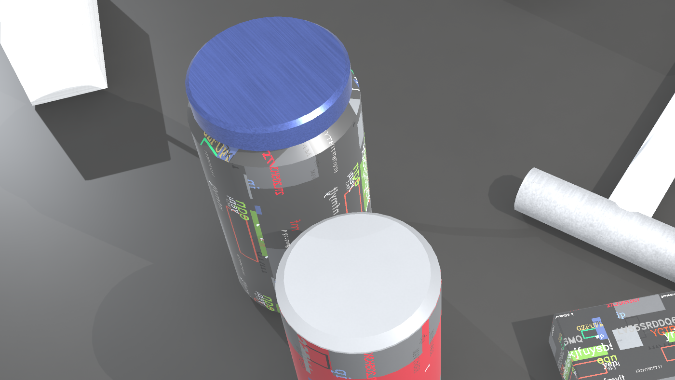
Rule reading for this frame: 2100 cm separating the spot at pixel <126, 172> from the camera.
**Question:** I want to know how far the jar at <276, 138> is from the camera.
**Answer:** 36.5 cm

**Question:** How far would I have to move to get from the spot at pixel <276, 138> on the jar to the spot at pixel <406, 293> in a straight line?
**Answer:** 8.5 cm

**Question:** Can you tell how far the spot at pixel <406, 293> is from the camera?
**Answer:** 33.7 cm

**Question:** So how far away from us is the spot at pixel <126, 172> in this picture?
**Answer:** 2100 cm can't be right. It looks like about 55.3 cm.

